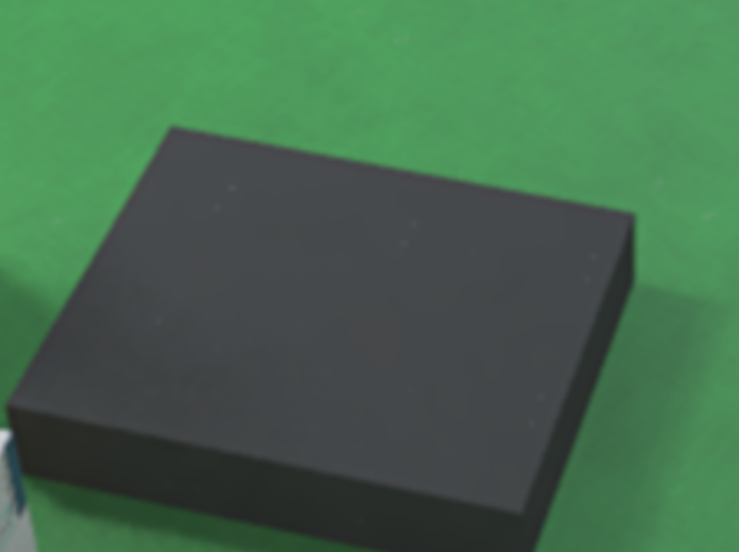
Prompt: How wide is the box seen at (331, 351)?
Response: approximately 0.24m

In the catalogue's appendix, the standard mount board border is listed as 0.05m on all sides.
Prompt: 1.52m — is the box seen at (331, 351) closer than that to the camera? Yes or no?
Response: yes

